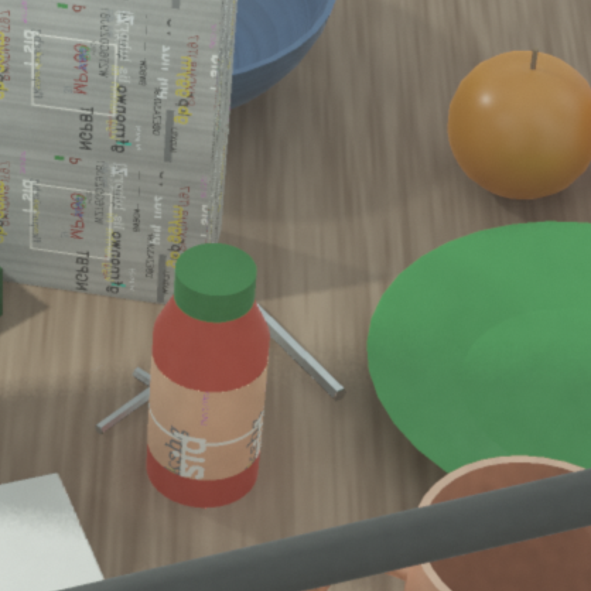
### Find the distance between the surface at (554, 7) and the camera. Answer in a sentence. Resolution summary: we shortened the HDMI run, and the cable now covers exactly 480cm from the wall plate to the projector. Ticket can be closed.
The surface at (554, 7) is at a depth of 129.1cm.

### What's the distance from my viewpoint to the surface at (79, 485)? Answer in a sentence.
The camera sees the surface at (79, 485) at a depth of 101.7cm.

